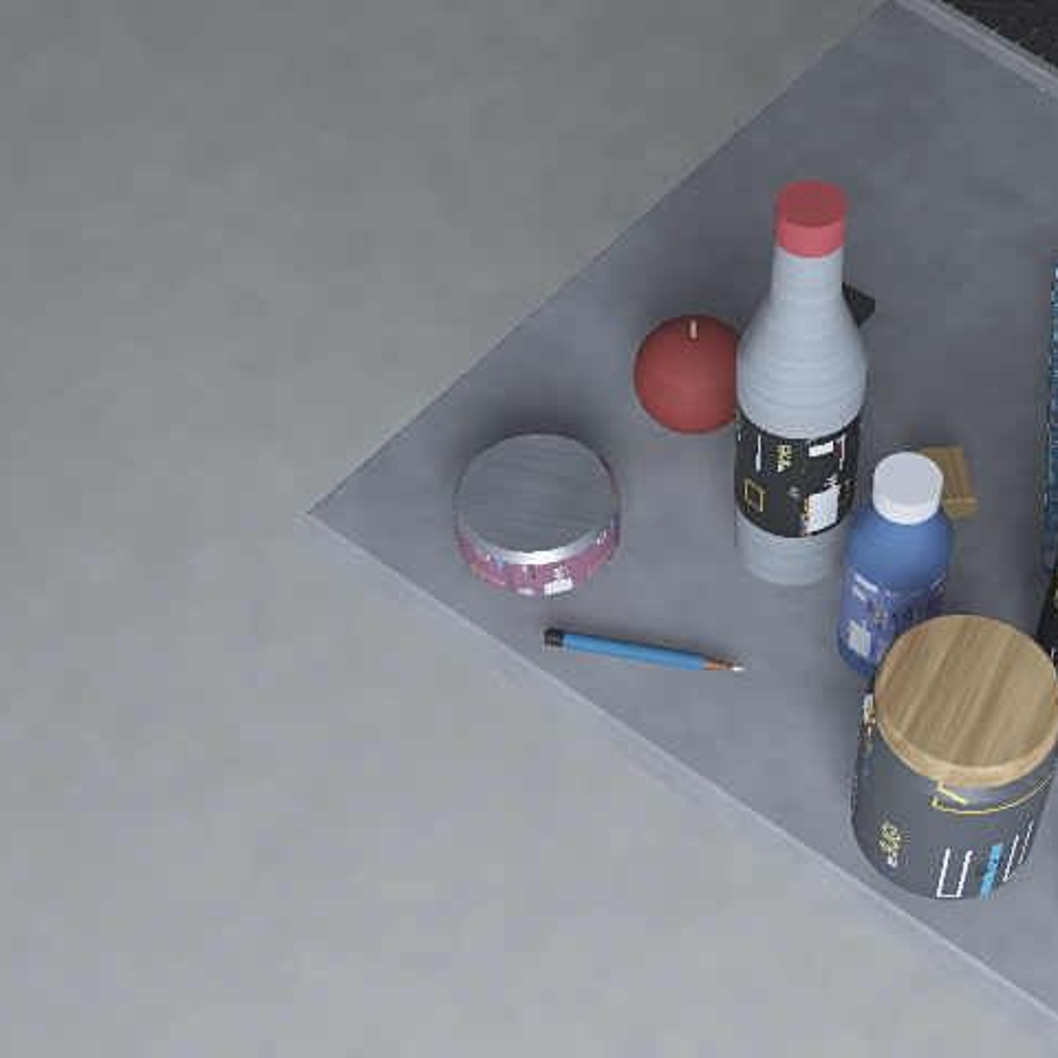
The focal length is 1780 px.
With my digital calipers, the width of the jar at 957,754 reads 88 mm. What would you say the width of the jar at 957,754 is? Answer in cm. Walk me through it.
Real size ~ 8.8 cm (as stated)
Answer: 8.8 cm
